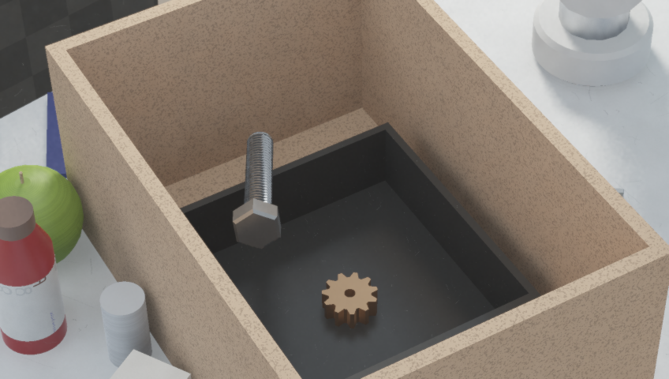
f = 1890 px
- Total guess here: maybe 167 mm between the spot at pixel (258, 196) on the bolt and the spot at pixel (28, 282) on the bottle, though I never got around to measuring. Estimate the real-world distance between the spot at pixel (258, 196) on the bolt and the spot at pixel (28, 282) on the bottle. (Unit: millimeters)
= 171
